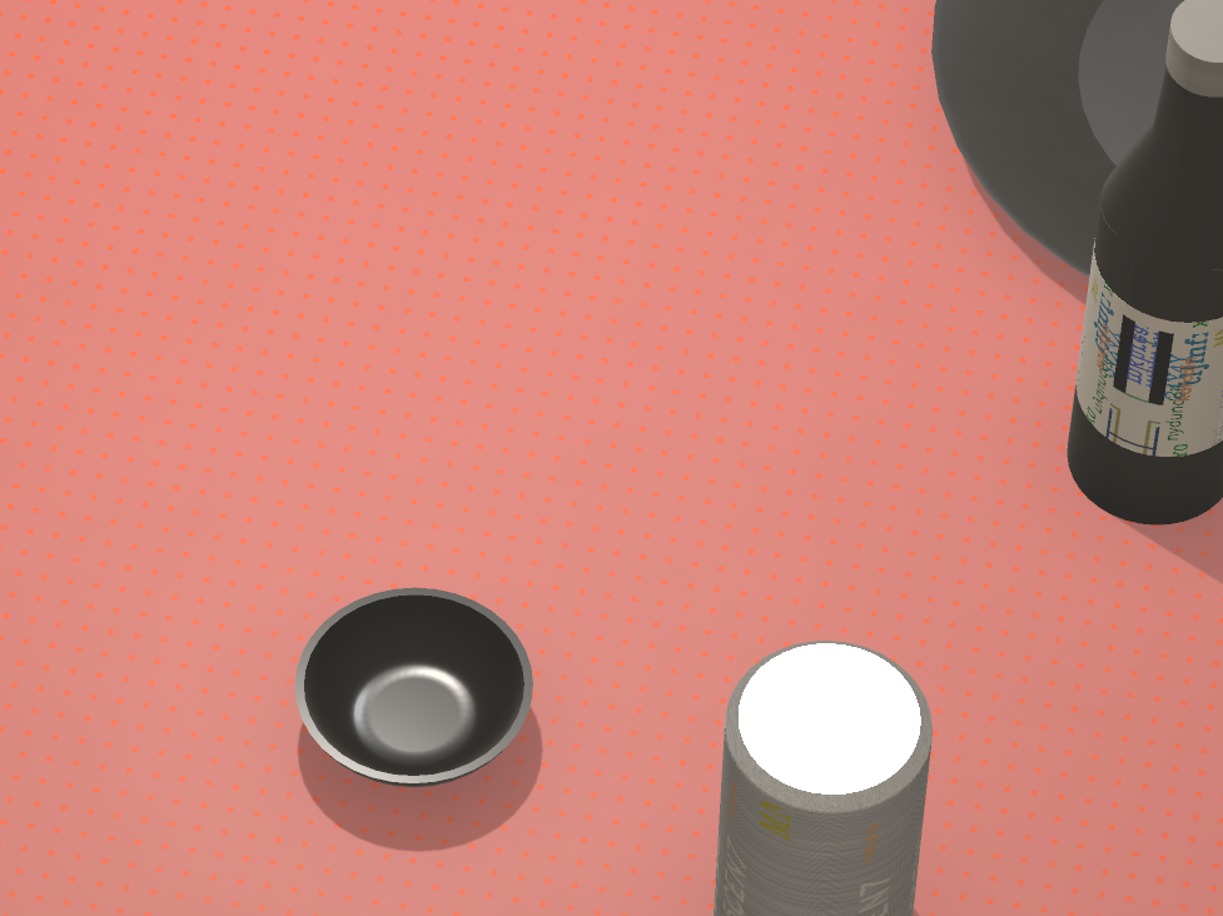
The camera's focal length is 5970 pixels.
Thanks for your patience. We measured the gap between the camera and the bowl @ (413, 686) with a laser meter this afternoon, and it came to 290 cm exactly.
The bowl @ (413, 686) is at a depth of 290 cm.
